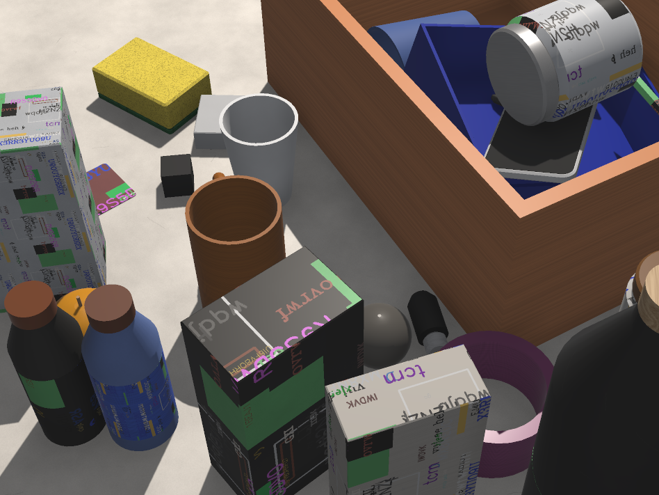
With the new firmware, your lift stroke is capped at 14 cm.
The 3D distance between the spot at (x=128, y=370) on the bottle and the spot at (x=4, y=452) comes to 14 cm.
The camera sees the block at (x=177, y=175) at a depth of 89 cm.
